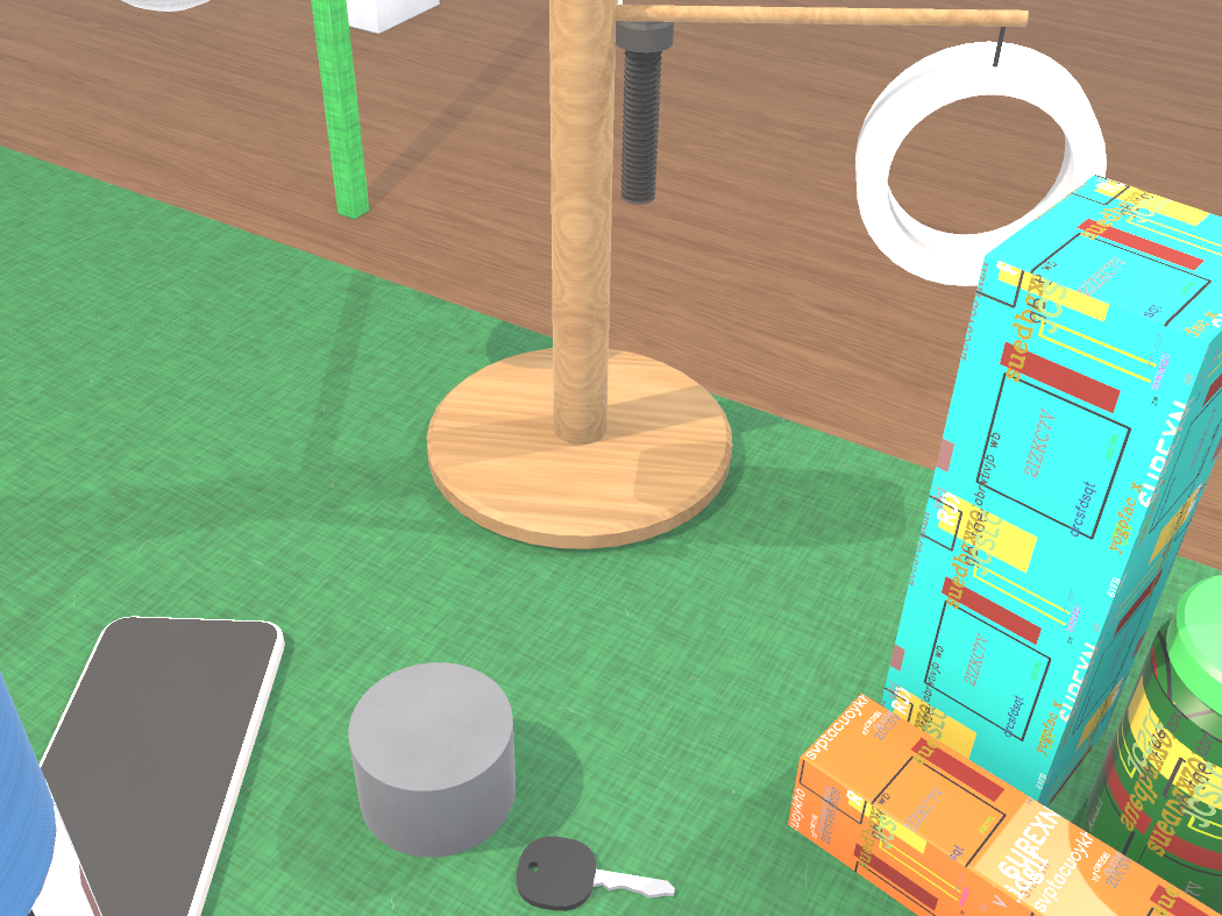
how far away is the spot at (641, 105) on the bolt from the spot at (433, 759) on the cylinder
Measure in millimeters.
383 millimetres
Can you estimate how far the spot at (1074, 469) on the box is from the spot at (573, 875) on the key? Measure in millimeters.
223 millimetres
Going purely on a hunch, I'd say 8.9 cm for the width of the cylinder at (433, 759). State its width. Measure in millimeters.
56 millimetres
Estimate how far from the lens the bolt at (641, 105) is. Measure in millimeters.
681 millimetres
